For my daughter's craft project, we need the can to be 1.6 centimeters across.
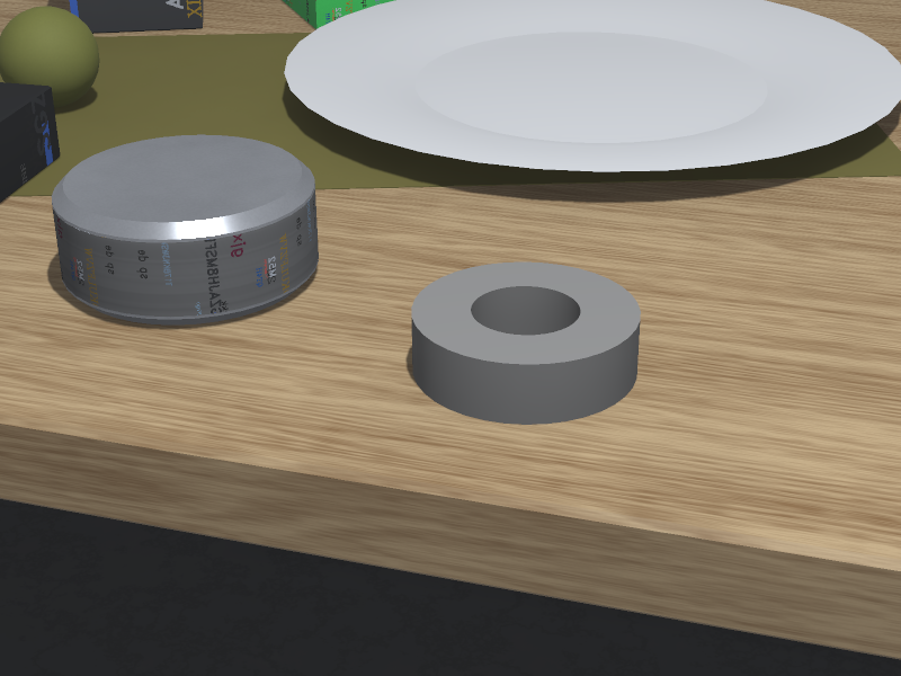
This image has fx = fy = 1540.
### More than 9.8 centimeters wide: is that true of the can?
no

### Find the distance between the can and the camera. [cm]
around 46.7 centimeters

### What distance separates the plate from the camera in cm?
around 68.3 centimeters

